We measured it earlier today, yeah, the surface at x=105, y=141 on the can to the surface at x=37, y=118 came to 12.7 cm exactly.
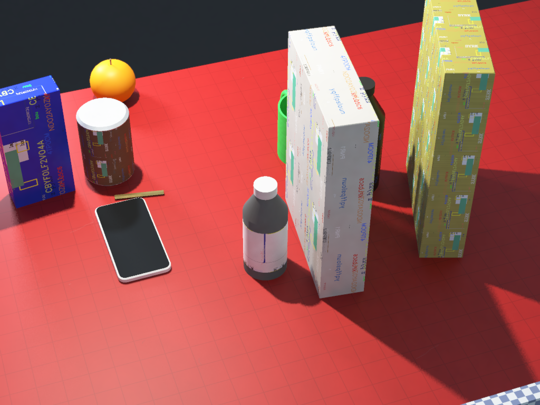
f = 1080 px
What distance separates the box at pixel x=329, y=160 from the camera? 152.9 cm
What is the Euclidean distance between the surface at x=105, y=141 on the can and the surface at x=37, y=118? 12.7 cm
